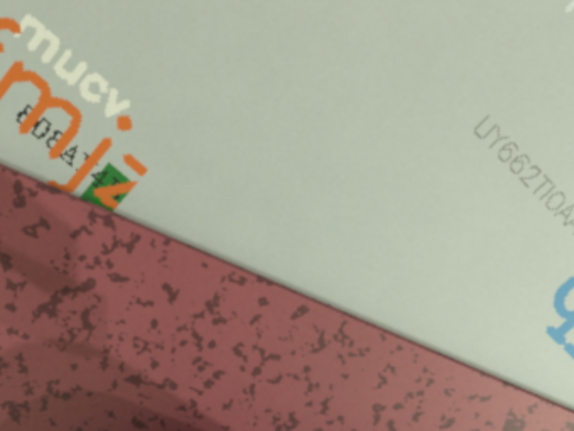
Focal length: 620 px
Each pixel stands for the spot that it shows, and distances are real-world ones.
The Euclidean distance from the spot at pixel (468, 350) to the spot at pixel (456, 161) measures 4 centimeters.
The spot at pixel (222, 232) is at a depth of 13 centimeters.
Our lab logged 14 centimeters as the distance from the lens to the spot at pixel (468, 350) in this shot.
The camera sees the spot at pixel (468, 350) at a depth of 14 centimeters.
